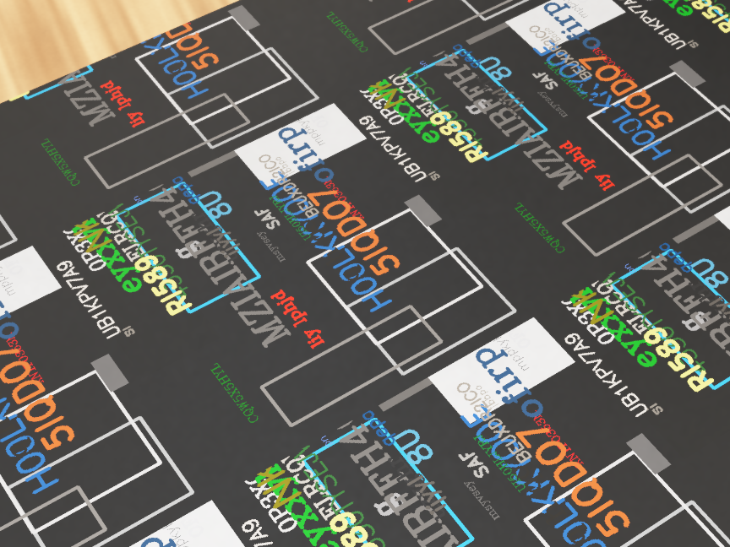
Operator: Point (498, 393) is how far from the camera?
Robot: About 8.8 inches.
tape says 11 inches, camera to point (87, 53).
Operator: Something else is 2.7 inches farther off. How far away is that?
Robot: 13.7 inches.
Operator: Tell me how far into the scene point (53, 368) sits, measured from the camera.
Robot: About 8.6 inches.
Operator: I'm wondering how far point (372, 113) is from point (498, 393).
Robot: About 2.2 inches.
